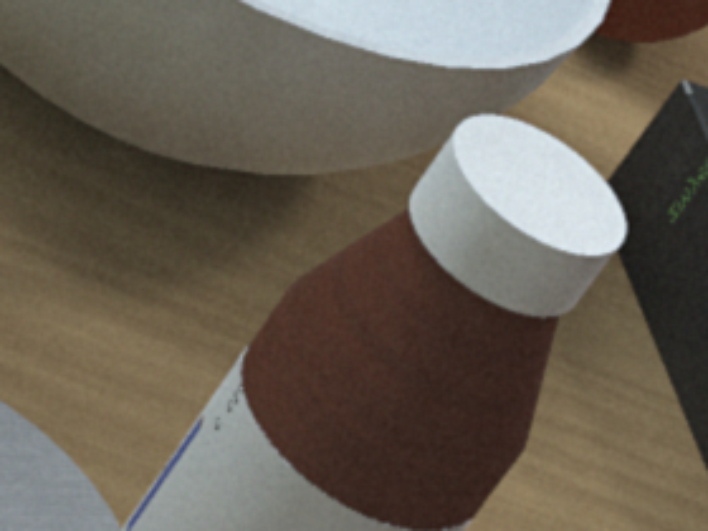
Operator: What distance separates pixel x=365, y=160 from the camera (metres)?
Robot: 0.75 m
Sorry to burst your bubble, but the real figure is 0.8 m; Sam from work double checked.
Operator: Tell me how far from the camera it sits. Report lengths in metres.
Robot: 0.8 m
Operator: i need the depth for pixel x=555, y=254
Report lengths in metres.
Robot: 0.6 m
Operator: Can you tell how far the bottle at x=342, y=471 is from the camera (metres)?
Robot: 0.61 m
